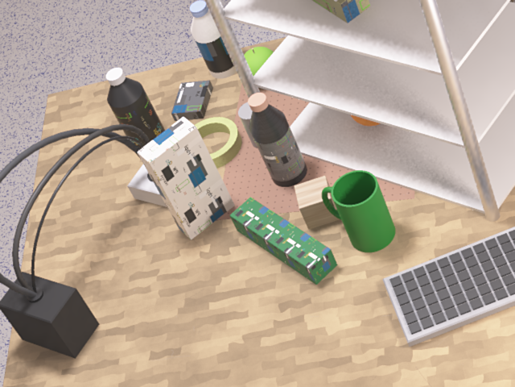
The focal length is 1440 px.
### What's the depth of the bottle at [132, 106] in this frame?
Approximately 2.46 meters.

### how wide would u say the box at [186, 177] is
Maybe 0.1 meters.

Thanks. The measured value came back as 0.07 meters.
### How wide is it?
0.07 meters, going by the figure you gave.

